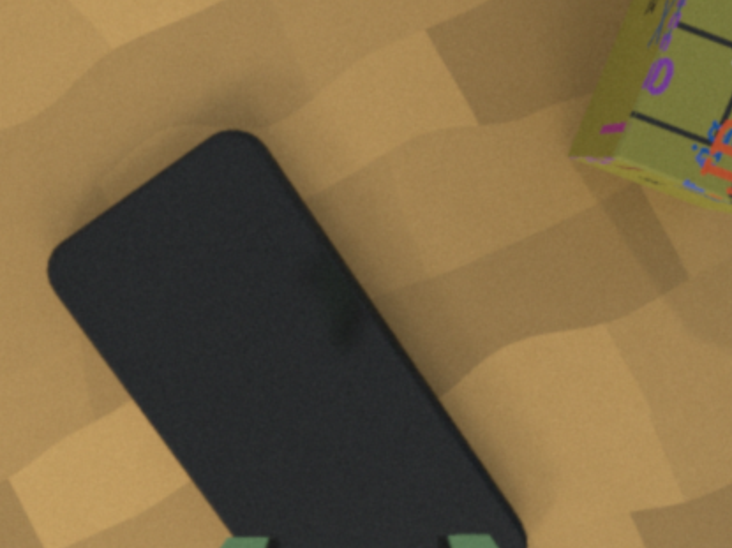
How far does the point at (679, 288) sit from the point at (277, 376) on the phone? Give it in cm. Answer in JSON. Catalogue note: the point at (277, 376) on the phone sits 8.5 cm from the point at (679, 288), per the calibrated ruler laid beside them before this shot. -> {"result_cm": 8.5}
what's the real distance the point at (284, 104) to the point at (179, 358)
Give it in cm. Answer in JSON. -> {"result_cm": 5.7}
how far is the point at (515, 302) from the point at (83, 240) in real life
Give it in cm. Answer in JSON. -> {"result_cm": 9}
